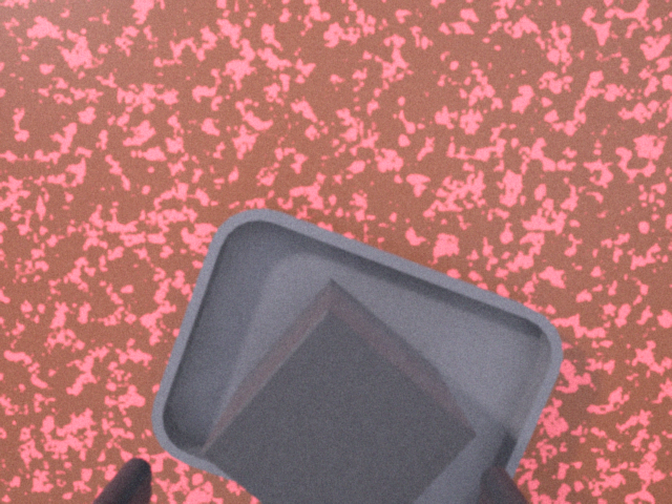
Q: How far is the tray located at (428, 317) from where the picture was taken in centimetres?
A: 18 cm
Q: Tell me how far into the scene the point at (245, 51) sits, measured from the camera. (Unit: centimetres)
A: 17.4 cm
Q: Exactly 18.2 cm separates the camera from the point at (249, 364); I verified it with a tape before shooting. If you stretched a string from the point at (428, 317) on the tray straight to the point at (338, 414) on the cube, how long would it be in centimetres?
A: 6.7 cm
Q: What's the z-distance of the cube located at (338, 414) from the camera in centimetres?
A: 12.6 cm
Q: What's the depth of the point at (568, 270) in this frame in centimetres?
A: 18.1 cm
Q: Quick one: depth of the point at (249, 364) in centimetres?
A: 18.2 cm
